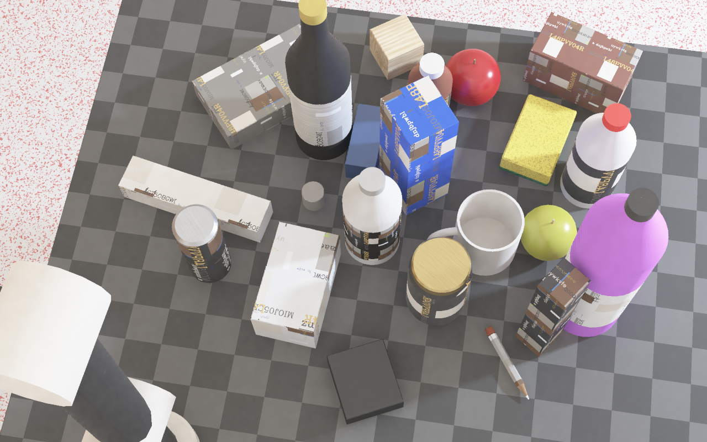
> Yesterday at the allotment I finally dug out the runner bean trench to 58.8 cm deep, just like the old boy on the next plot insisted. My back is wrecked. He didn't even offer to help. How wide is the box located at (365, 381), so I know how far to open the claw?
It's about 7.1 cm across.
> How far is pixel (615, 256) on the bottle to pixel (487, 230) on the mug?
Roughly 29.1 cm in a straight line.
